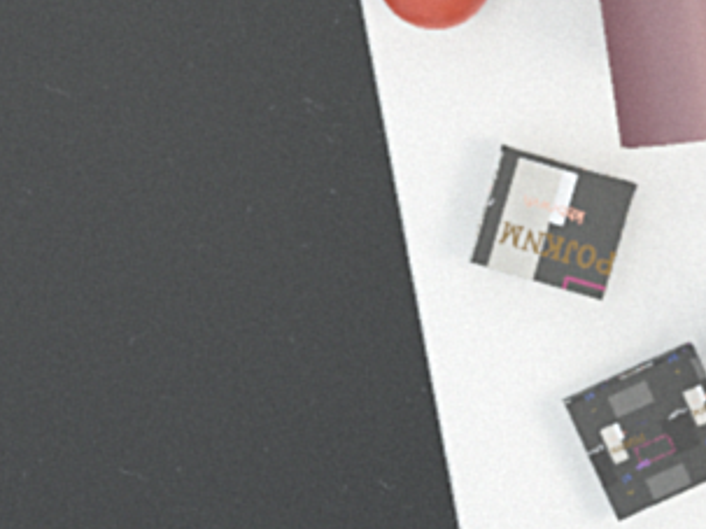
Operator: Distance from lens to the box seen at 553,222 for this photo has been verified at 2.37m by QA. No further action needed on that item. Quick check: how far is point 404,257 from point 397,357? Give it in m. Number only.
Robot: 0.11
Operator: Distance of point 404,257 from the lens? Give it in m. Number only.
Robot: 3.55
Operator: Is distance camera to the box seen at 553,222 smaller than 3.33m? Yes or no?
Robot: yes
